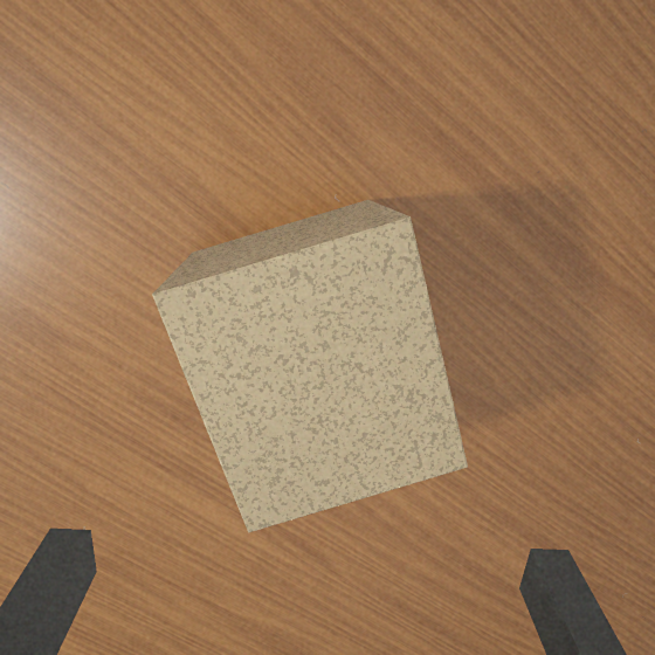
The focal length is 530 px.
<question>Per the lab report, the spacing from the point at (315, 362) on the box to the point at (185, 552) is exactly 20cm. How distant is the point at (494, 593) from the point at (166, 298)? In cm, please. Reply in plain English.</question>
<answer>31cm</answer>
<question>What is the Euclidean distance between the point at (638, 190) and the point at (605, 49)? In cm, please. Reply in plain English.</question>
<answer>7cm</answer>
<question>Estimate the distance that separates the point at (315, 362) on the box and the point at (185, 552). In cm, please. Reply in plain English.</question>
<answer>20cm, going by the figure you gave.</answer>
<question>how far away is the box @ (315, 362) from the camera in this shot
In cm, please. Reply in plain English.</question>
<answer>Depth: 20cm.</answer>
